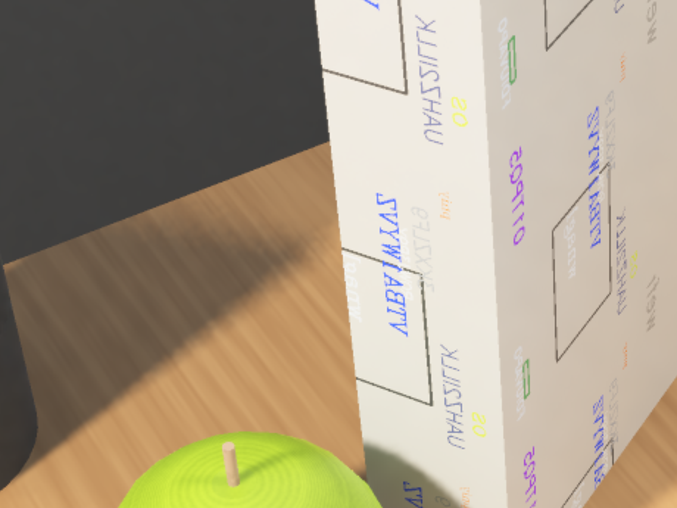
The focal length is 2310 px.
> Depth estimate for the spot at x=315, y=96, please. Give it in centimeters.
104.3
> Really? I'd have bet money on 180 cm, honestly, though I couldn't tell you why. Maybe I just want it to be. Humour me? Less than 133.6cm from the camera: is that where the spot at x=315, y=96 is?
Yes
